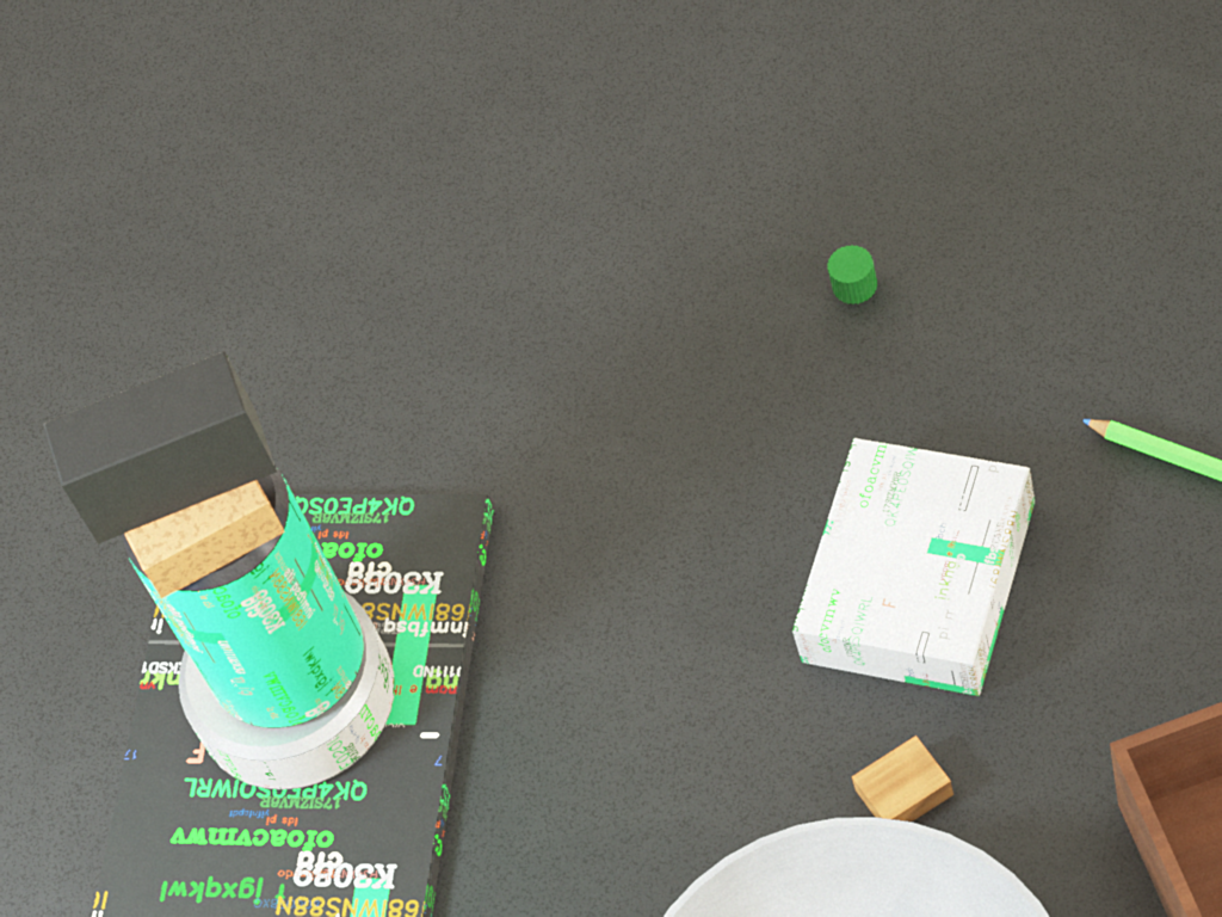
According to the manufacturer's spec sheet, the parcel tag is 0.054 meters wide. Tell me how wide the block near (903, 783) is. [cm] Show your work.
Depth ~ 132.9 cm
Endpoints: (868, 807), (936, 764)
Apparent span = sqrt((936 - 868)**2 + (807 - 764)**2) = 80 px
Focal length ~ 3350 px
Real span = depth * apparent span / focal length = 132.9 * 80 / 3350 = 3.2 cm
